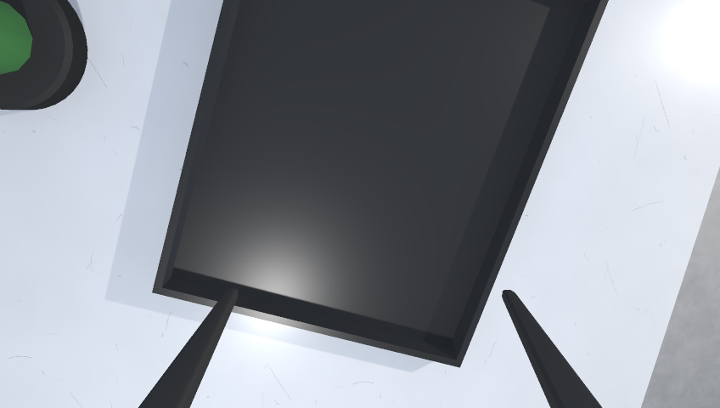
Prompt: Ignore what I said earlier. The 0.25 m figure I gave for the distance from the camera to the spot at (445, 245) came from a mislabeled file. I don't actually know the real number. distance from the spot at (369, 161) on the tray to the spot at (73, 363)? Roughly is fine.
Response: About 0.29 m

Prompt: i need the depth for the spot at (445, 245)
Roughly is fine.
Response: About 0.33 m

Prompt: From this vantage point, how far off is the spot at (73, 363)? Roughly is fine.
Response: About 0.32 m

